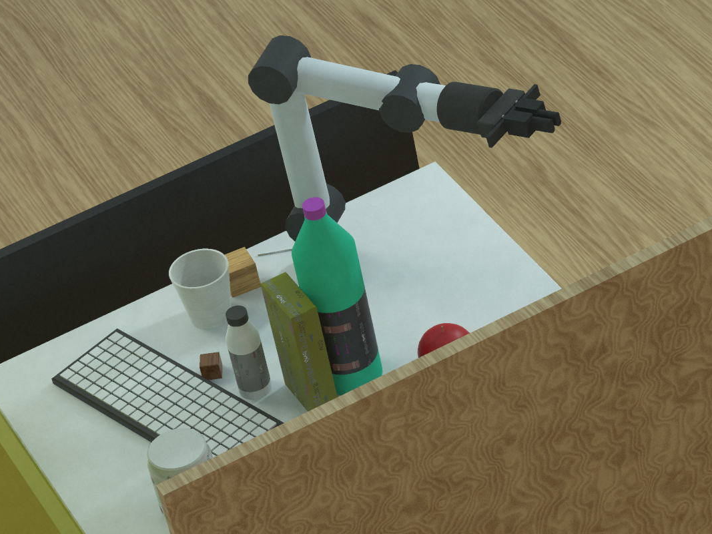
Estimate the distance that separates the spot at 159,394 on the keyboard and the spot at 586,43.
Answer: About 1.83 metres.
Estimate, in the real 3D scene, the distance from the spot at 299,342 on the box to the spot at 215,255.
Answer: About 0.32 metres.
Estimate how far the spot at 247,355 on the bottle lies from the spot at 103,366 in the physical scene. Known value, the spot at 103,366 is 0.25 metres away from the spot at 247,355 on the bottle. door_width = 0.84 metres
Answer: 0.25 metres.
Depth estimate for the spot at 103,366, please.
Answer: About 4.11 metres.
